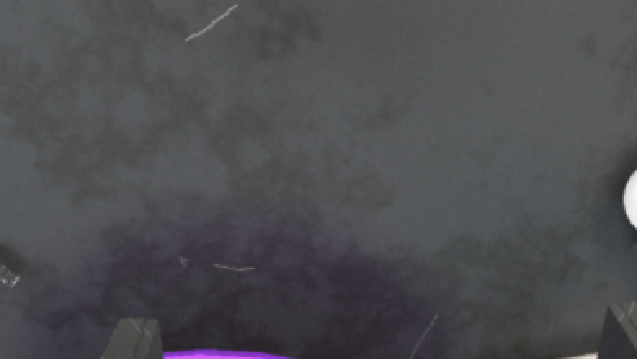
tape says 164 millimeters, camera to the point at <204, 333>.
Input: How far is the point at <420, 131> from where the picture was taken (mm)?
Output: The camera is 143 millimeters from the point at <420, 131>.
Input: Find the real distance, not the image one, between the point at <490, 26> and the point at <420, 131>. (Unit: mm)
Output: It comes to 24 millimeters.
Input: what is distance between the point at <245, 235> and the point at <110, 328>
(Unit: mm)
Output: 40 millimeters
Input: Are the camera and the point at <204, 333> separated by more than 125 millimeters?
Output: Yep.
